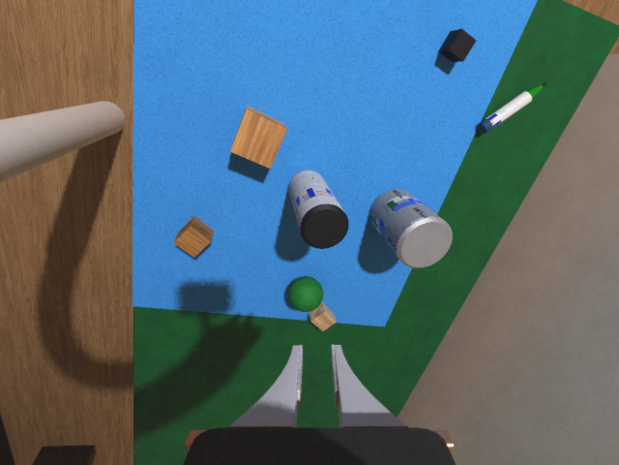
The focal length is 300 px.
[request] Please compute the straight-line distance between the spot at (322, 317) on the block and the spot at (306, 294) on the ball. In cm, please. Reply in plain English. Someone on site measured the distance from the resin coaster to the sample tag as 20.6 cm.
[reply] Looks like 8.6 cm.
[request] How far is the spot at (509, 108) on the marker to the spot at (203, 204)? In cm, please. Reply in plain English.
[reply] 44.1 cm or so.
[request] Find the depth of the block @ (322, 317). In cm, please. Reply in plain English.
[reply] 52.5 cm or so.
